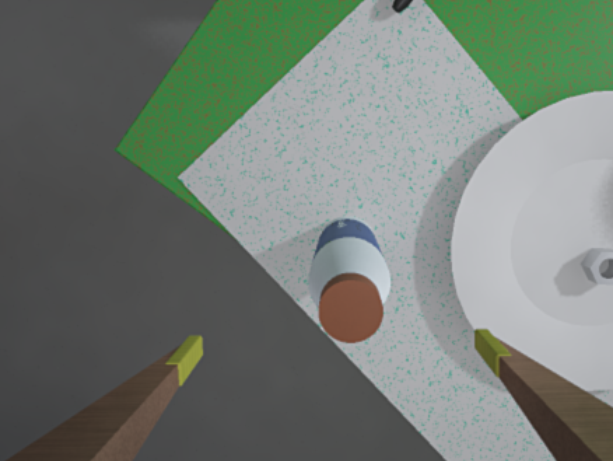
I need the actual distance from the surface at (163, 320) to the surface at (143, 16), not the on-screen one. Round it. 74 cm
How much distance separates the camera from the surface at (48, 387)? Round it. 120 cm
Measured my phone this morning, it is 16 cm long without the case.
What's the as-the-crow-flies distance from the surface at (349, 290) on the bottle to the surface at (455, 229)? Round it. 16 cm
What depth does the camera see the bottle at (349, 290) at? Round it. 19 cm
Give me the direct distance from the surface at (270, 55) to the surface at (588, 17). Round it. 24 cm
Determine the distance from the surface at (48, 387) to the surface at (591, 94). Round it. 137 cm
